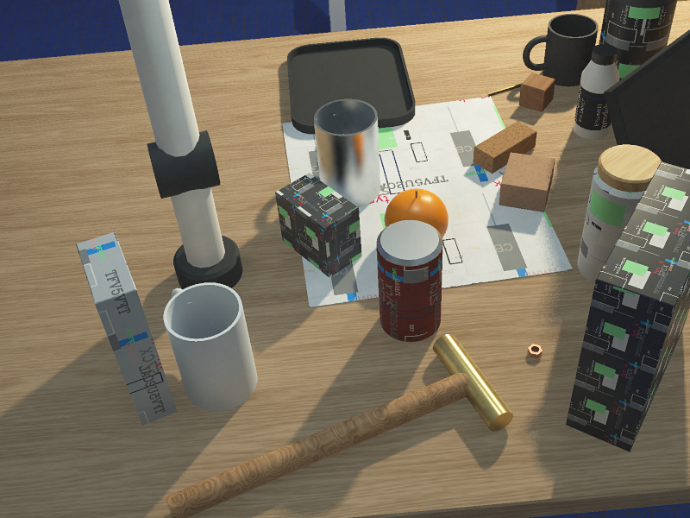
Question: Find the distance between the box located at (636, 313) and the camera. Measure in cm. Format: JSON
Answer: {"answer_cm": 67.9}

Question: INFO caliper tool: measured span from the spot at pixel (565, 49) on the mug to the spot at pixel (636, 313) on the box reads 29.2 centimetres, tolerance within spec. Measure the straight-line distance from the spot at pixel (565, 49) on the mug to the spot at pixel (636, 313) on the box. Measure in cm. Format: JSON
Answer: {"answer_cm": 29.2}

